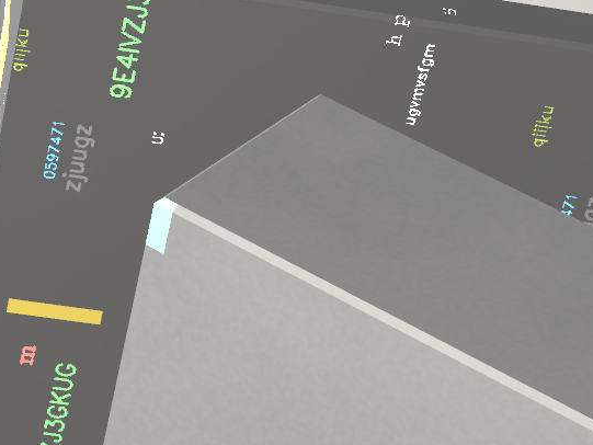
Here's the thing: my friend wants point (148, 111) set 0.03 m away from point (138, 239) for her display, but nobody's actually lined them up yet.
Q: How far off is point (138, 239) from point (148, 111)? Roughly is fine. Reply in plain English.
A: About 0.02 m apart.
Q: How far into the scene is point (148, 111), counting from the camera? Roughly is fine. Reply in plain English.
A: 0.41 m from the camera.
